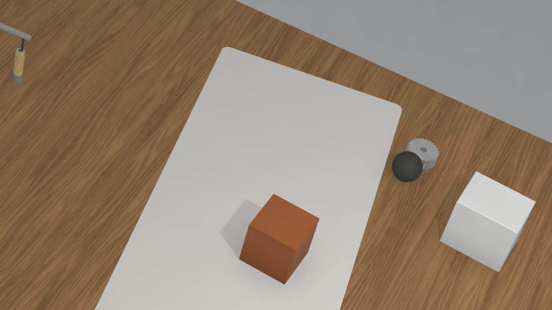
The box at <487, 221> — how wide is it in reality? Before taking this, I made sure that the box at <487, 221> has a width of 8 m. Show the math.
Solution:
8 m can't be right, so I'll go by the picture.
Distance from the camera: about 171.5 cm
Edges: (455, 205), (518, 237)
Size in pixels = sqrt((518 - 455)^2 + (237 - 205)^2) = 71 px
Focal length: about 1420 px
Real size = distance from the camera * size in pixels / focal length = 171.5 * 71 / 1420 = 8.6 cm
